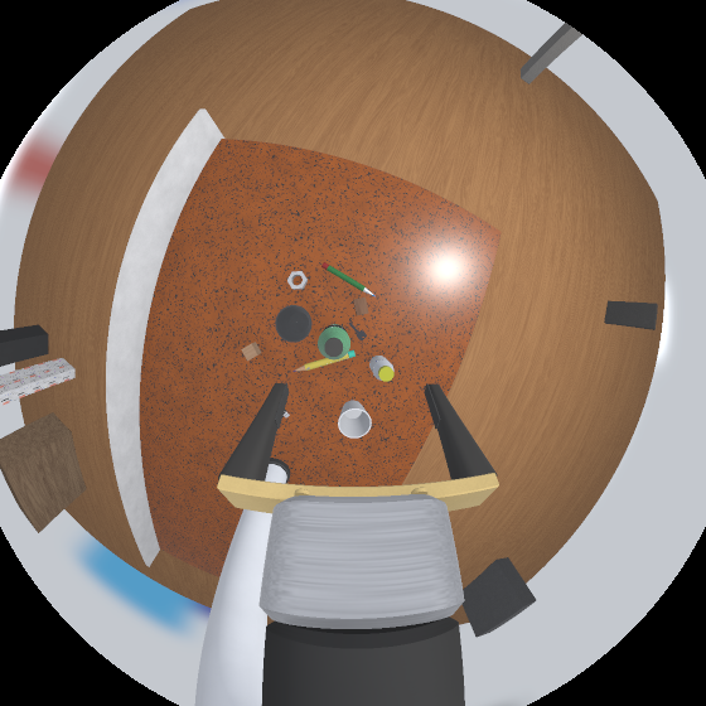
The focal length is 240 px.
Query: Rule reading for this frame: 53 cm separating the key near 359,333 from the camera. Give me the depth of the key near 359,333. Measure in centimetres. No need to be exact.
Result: 53 cm.
